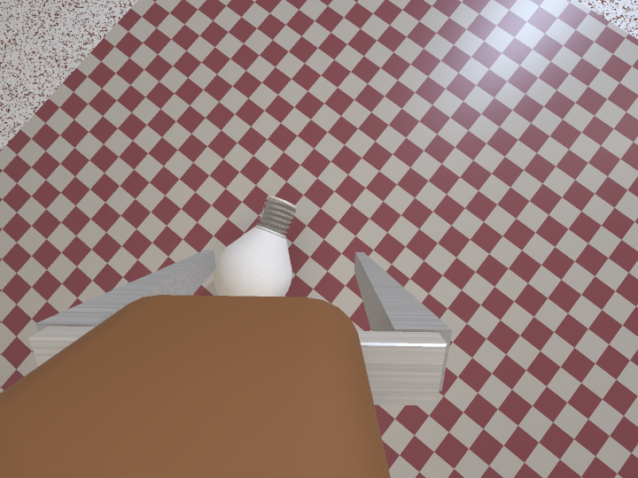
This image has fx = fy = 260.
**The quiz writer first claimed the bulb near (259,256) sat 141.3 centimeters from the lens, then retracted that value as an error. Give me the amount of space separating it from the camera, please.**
Depth: 17.2 centimeters.

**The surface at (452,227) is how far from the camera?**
The camera is 22.1 centimeters from the surface at (452,227).

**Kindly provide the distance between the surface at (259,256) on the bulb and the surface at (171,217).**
I'd say 11.4 centimeters.

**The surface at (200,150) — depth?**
23.4 centimeters.

